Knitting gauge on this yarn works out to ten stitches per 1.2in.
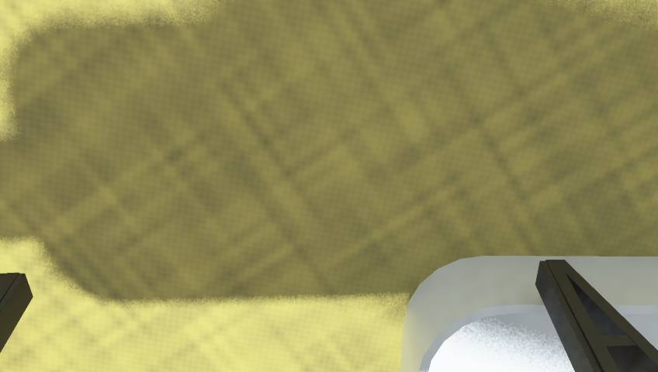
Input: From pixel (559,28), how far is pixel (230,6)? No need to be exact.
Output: approx 3in
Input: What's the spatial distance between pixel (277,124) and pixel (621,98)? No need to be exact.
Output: Estimated: 3in.
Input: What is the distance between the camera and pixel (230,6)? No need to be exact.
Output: I'd say 5in.
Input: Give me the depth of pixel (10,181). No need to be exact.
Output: The depth is 6in.
